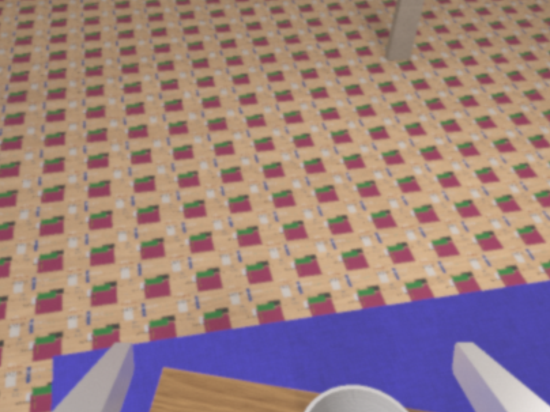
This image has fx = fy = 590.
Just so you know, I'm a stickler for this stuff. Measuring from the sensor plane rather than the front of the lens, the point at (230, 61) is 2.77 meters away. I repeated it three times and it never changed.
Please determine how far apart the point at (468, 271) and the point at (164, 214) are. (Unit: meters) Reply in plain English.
1.03 meters
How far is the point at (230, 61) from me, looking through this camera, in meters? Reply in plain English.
That's 2.77 meters.
